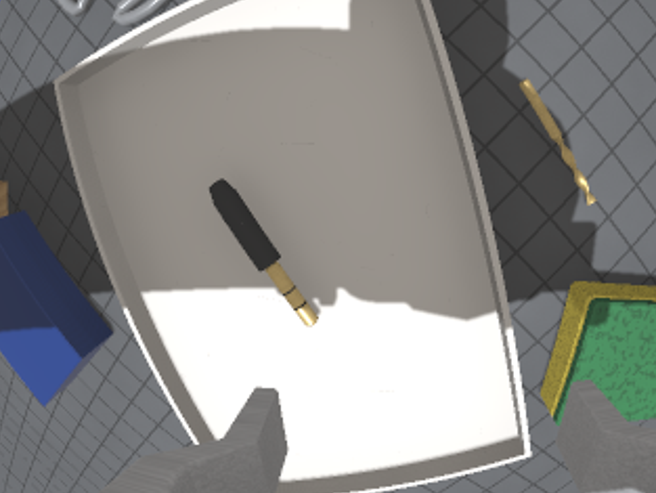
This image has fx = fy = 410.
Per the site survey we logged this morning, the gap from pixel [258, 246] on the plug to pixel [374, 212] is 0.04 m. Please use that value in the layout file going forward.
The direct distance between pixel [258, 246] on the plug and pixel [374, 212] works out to 0.04 m.
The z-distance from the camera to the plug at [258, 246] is 0.14 m.
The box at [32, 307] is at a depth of 0.14 m.
